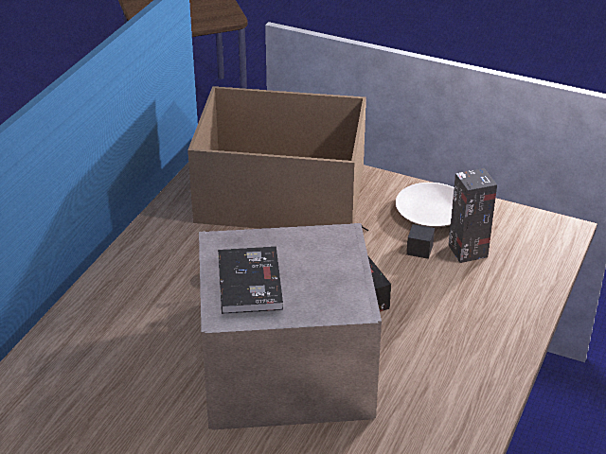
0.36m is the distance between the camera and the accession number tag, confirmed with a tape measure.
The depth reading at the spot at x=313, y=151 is 3.03m.
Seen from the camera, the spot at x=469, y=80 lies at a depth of 3.16m.
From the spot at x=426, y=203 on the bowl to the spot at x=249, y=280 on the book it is 0.81m.
